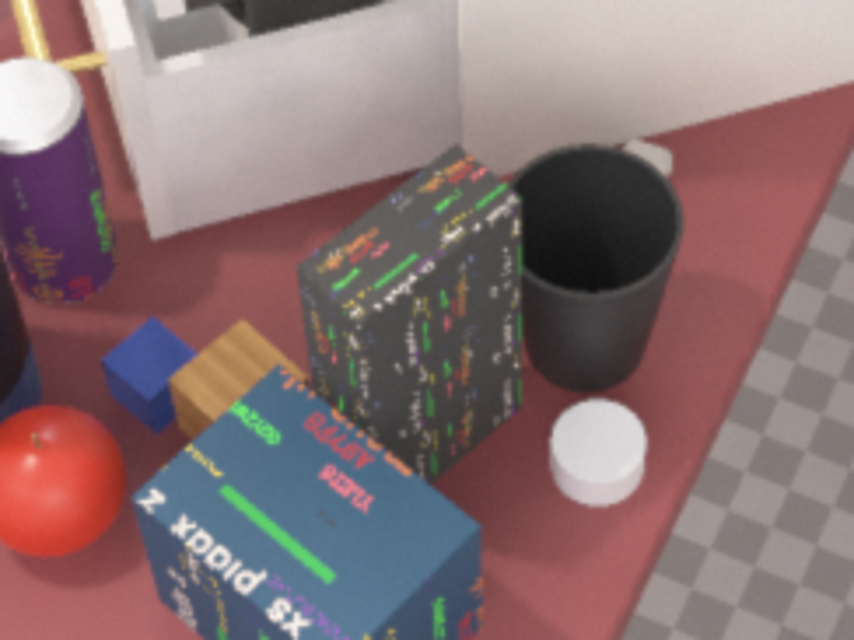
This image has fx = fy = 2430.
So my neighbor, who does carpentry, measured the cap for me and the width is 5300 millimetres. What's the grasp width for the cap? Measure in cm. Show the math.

5300 millimetres can't be right, so I'll go by the picture.
Distance ≈ 111.3 cm
Edges: (554, 452), (642, 452)
Size in pixels = 642 − 554 = 88 px
Real size = distance × size in pixels ÷ focal length = 111.3 × 88 ÷ 2430 = 4.0 cm
